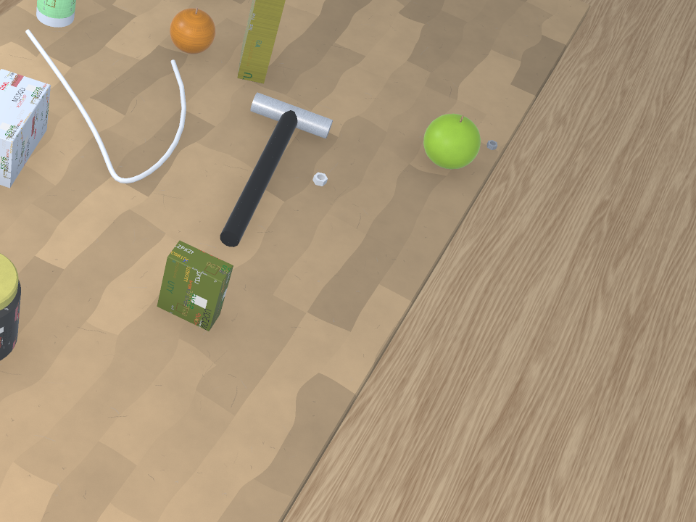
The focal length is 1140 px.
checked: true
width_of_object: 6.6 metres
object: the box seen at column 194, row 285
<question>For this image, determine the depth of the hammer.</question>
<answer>1.47 metres</answer>
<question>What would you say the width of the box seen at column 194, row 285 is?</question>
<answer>Roughly 0.07 metres. The 6.6 metres figure must have the wrong number or unit.</answer>
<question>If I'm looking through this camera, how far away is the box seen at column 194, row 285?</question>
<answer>1.25 metres</answer>
